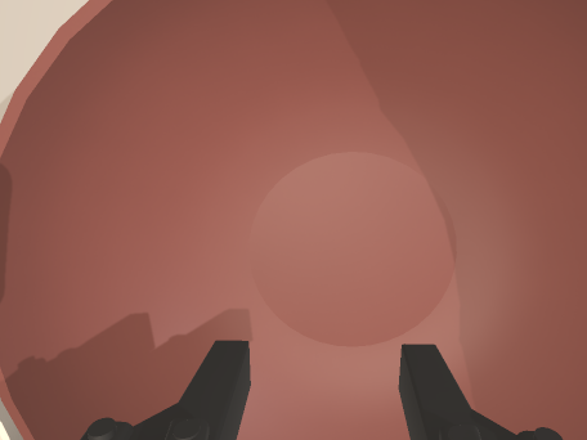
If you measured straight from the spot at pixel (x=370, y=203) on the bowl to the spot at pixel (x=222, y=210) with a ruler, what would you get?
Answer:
Straight line: 2.2 in.
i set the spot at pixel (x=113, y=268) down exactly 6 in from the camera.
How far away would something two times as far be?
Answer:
That comes to 12 in.
